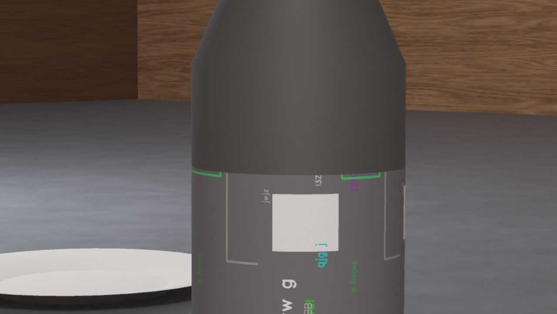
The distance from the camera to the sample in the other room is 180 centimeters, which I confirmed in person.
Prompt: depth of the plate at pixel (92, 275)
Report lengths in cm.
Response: 116 centimeters

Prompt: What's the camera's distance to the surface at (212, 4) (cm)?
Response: 481 centimeters

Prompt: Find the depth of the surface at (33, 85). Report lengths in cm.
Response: 473 centimeters

